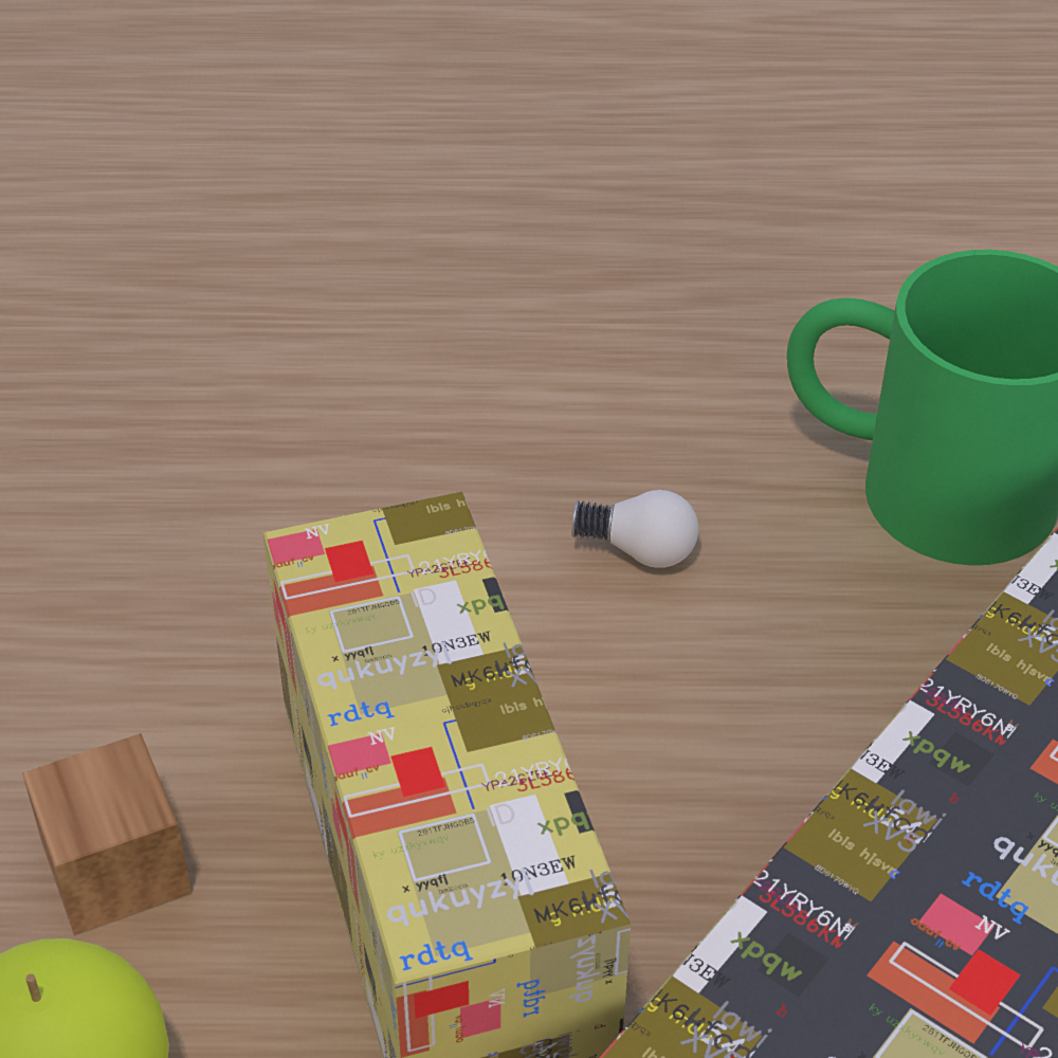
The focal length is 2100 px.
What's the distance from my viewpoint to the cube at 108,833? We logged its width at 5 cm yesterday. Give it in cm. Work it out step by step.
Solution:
True size ≈ 5.0 cm (from the question)
Edges: (45, 854), (171, 810)
Size in the image = √((171 − 45)² + (854 − 810)²) = 133 px
Distance = focal length × true size / size in the image = 2100 × 5.0 / 133 = 78.9 cm
